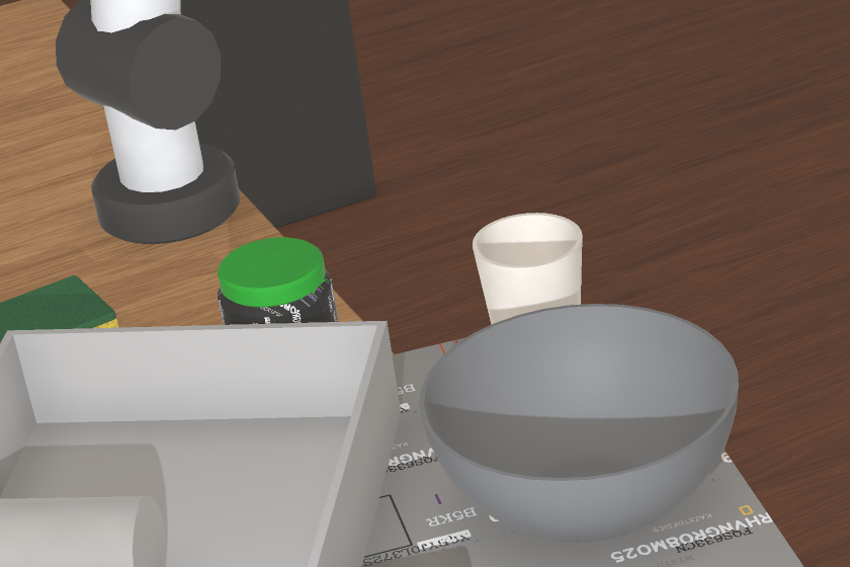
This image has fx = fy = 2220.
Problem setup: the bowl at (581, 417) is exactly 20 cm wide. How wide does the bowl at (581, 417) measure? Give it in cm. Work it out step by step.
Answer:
Actual size = 20.0 cm (your figure)
Answer: 20.0 cm
